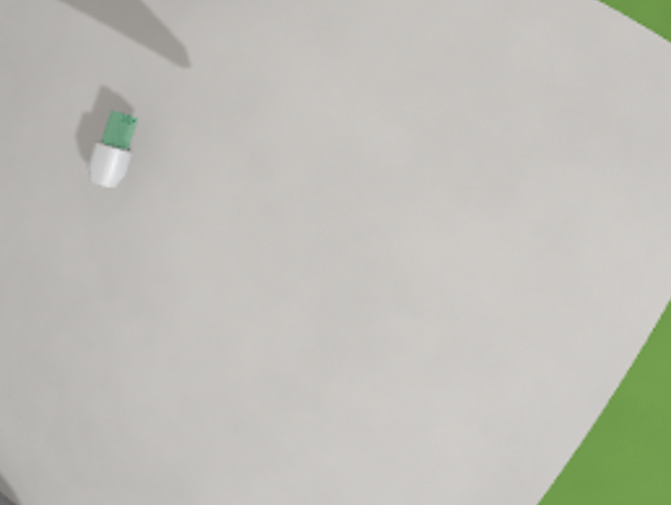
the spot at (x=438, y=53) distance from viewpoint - 20.6 cm
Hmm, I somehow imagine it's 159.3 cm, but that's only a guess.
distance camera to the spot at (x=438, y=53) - 20.6 cm
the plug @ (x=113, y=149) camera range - 22.7 cm
